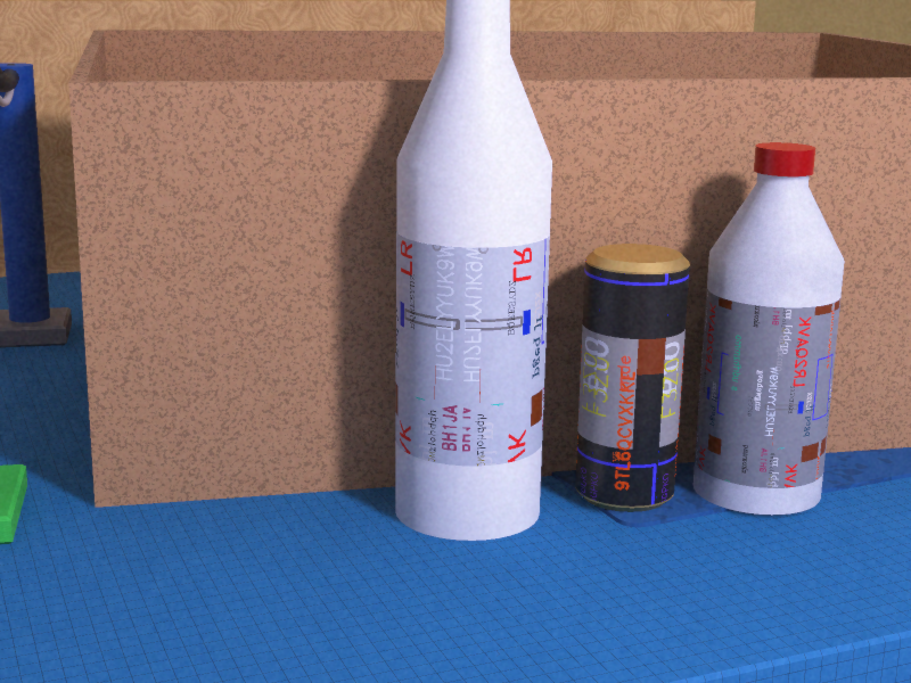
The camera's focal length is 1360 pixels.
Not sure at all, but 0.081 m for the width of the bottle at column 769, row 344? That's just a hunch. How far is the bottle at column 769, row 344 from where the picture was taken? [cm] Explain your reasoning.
Physical size ≈ 6.7 cm
Edges: (704, 322), (836, 334)
Size in the image = √((836 - 704)² + (334 - 322)²) = 133 px
Distance from the camera = focal length · physical size / size in the image = 1360 · 6.7 / 133 = 68.5 cm
